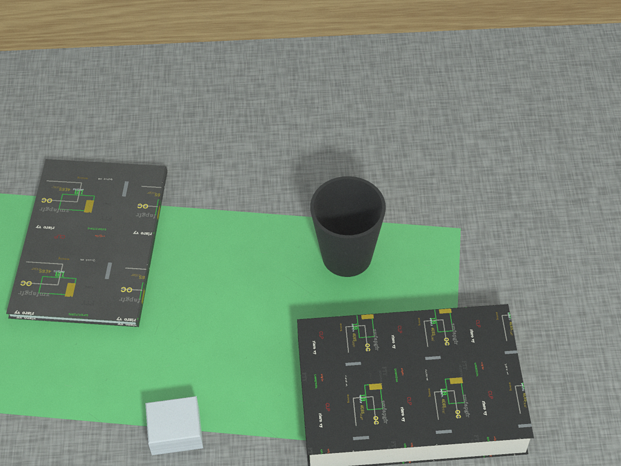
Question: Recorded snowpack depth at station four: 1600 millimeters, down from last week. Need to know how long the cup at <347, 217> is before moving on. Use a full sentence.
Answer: The true length of the cup at <347, 217>, not its pixel size, is 90 millimeters.

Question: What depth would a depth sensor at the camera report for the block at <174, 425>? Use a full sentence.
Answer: Seen from the camera, the block at <174, 425> lies at a depth of 976 millimeters.

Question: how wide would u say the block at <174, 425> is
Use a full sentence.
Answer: The true width of the block at <174, 425> is 43 millimeters.

